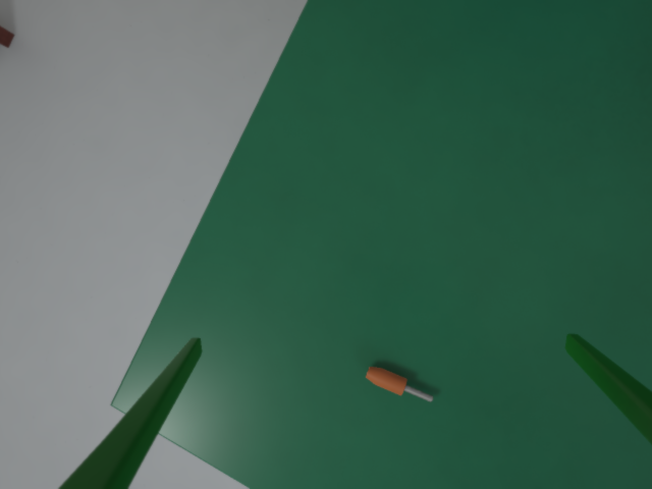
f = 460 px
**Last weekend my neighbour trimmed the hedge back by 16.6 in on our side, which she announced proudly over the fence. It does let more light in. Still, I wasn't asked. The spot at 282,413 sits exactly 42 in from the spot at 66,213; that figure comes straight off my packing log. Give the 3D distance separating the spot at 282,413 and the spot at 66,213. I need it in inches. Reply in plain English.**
You said it's 42 in.

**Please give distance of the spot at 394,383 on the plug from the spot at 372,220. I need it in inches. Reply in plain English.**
I get 3.5 in.

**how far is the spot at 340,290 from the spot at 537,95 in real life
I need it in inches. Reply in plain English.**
Straight line: 6 in.

